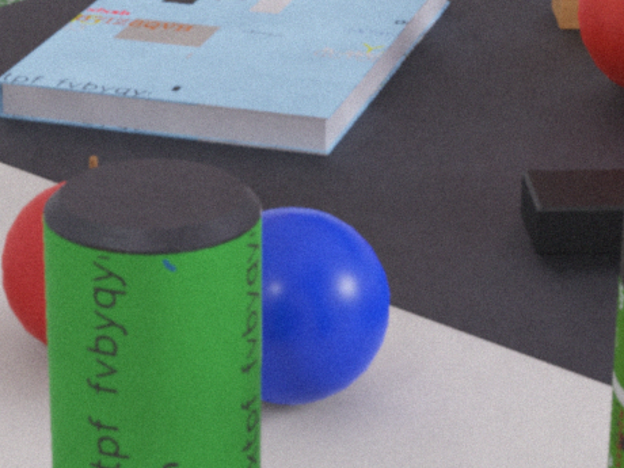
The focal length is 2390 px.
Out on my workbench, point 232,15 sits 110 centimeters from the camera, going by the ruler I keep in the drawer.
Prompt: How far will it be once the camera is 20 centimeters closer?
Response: 90 centimeters

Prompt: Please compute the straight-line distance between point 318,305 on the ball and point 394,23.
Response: 36.8 centimeters

